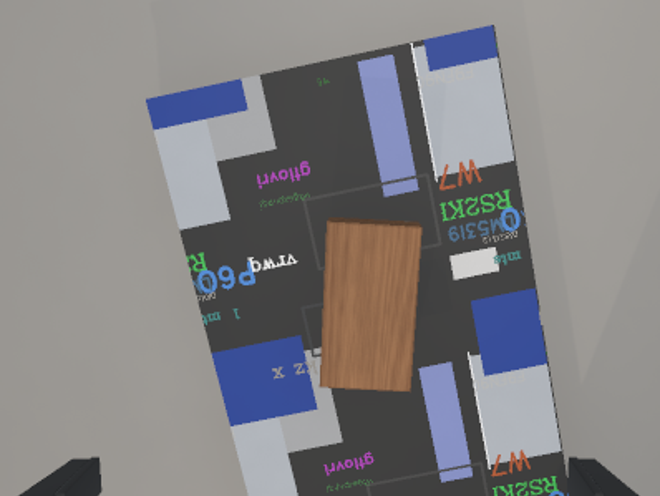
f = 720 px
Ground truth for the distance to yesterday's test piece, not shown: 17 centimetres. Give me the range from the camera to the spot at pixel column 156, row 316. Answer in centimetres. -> approximately 38.2 centimetres
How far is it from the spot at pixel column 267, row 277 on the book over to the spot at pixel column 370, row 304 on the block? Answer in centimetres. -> approximately 5.7 centimetres
